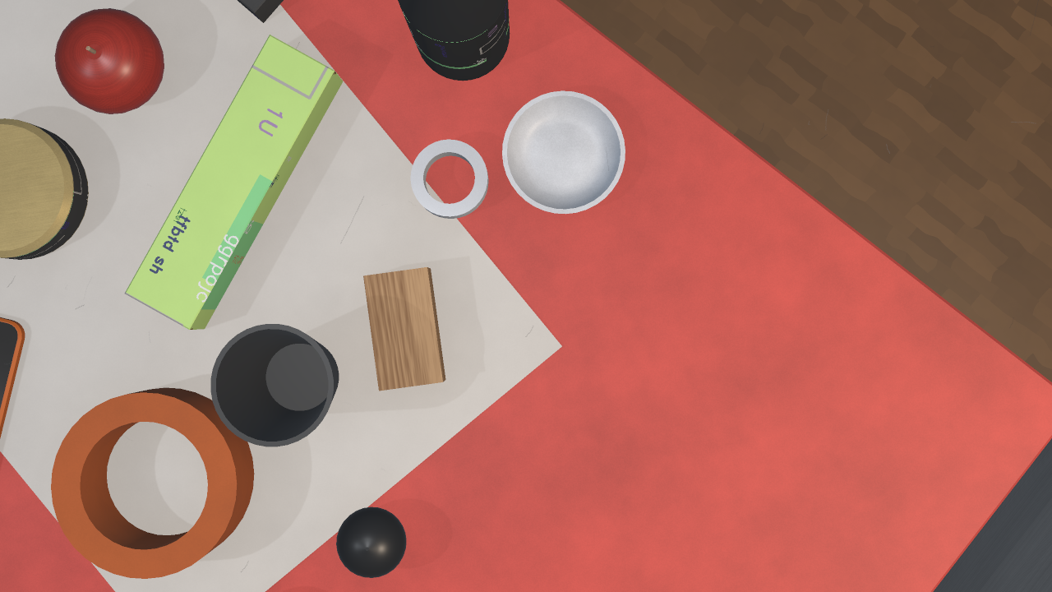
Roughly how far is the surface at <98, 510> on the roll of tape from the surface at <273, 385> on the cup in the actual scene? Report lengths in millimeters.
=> 128 millimetres
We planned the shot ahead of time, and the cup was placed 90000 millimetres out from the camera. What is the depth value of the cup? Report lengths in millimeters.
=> About 797 millimetres, going by the photo. Is 90000 millimetres a typo?
